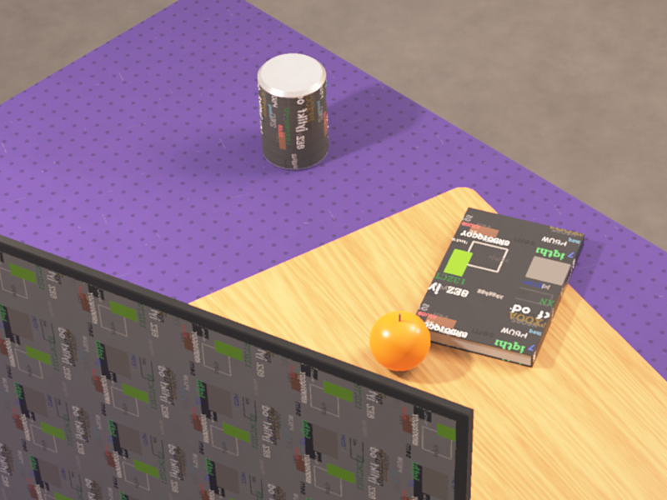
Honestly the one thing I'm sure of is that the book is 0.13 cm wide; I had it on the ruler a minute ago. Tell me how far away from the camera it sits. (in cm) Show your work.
0.13 cm can't be right, so I'll go by the picture.
Actual size ≈ 13.5 cm
Opposite edges: (441, 260), (557, 309)
Size in the image = √((557 - 441)² + (309 - 260)²) = 126 px
Focal length ≈ 1980 px
Depth = focal length · actual size / size in the image = 1980 · 13.5 / 126 = 212.1 cm
